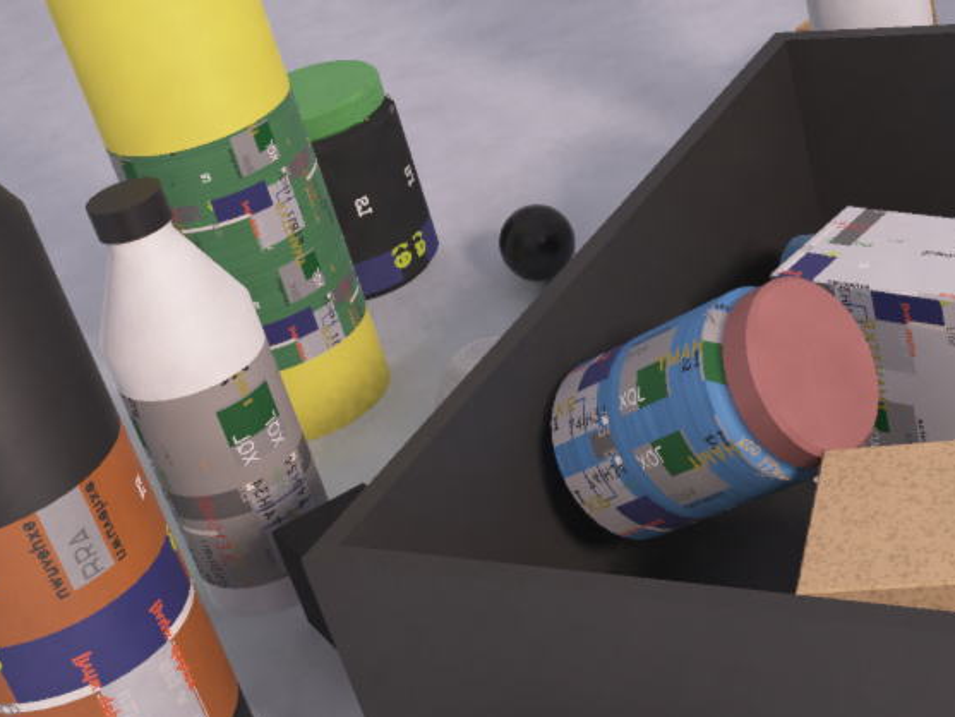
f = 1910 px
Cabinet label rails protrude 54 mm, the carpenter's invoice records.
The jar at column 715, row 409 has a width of 68 mm.
